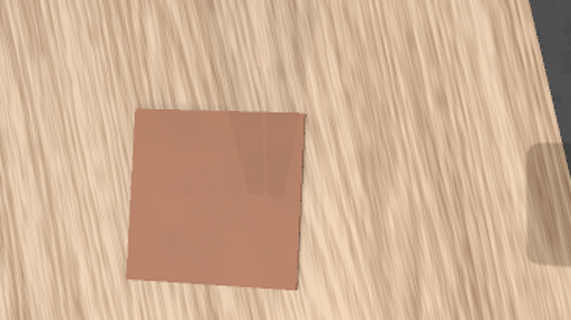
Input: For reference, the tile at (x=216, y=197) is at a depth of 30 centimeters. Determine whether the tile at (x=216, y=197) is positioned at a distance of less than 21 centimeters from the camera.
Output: No
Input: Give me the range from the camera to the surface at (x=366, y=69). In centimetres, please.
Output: The camera sees the surface at (x=366, y=69) at a depth of 30 centimeters.
